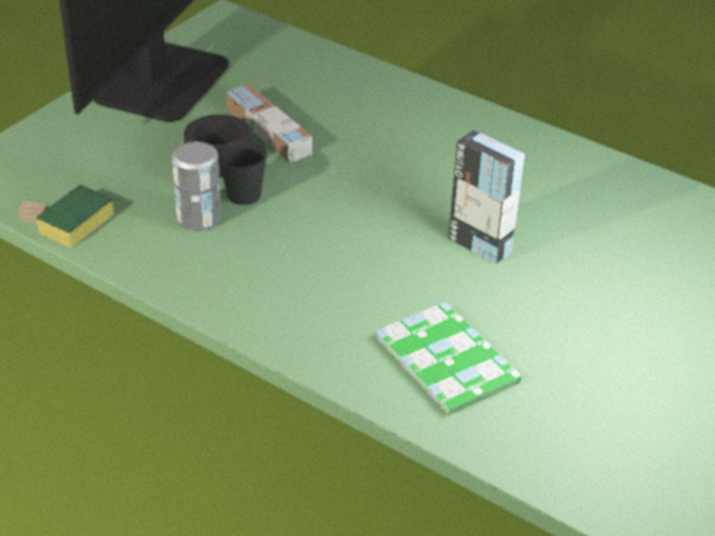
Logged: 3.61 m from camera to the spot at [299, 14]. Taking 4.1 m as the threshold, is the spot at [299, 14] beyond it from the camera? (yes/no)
no

